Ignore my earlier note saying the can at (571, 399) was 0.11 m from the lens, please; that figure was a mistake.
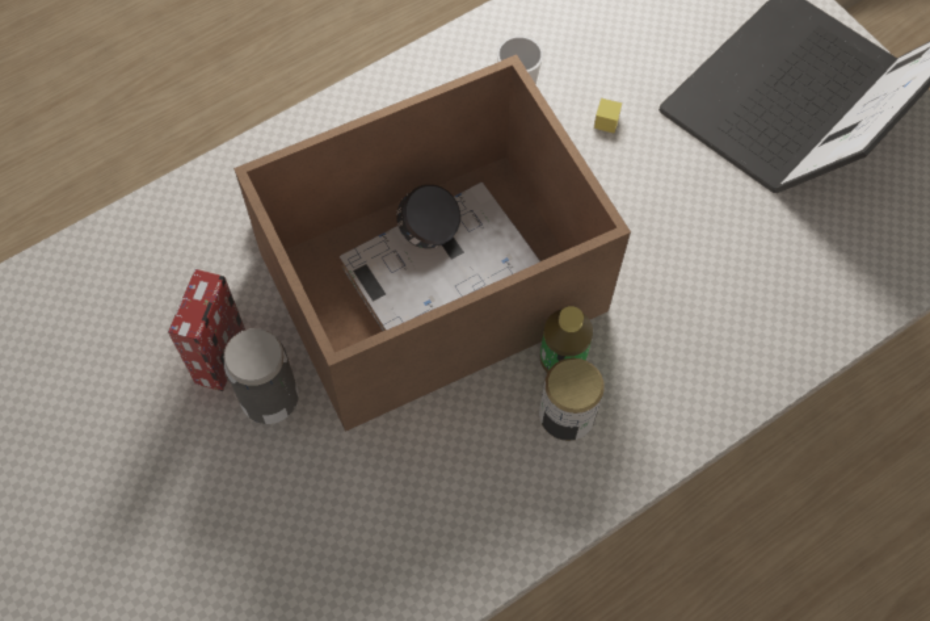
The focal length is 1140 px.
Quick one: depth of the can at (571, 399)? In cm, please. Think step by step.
Physical span ≈ 6.9 cm
Edge pixels: (544, 390), (597, 408)
Span in the image = √((597 − 544)² + (408 − 390)²) = 56 px
Distance from the camera = focal length × physical span / span in the image = 1140 × 6.9 / 56 = 140.5 cm
